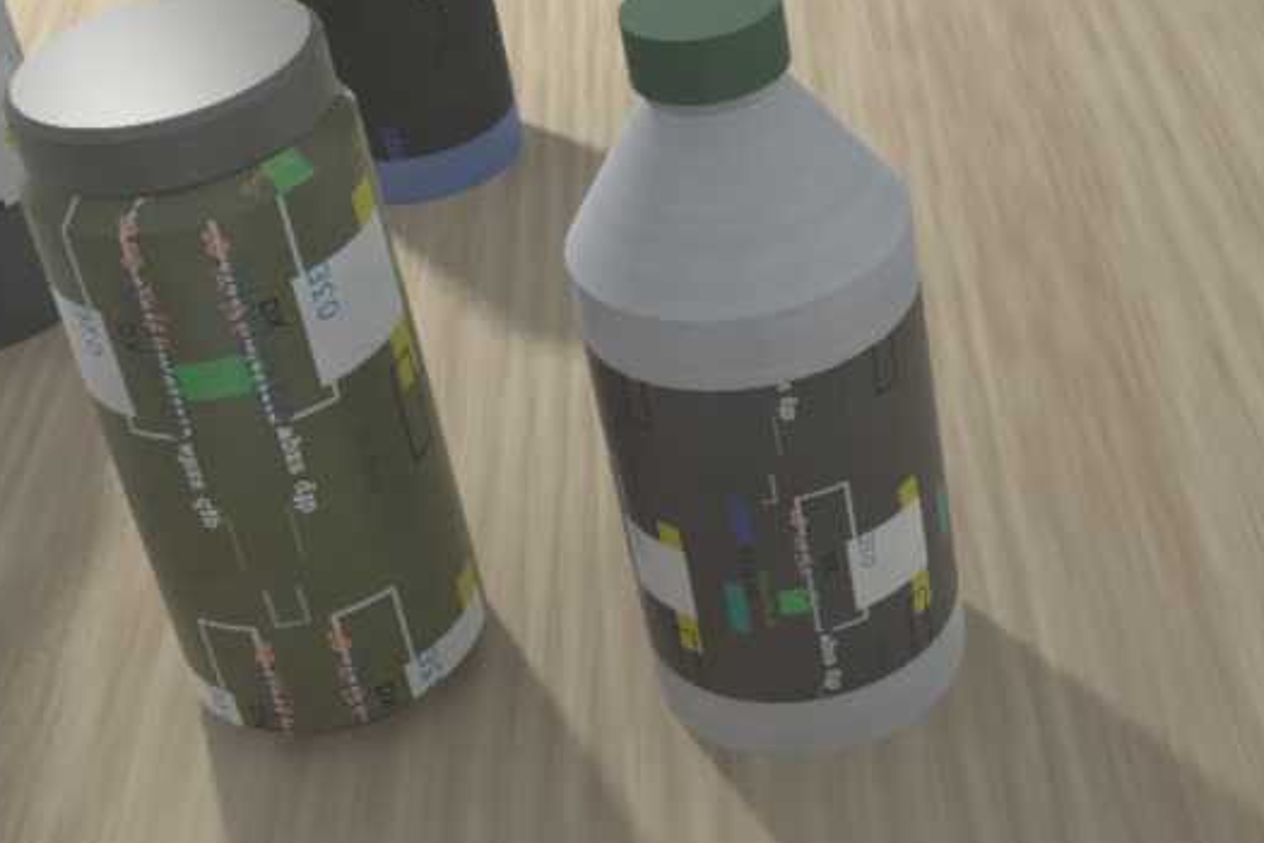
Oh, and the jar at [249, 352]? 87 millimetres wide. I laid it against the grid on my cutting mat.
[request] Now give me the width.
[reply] 87 millimetres
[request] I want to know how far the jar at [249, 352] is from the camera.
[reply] Approximately 604 millimetres
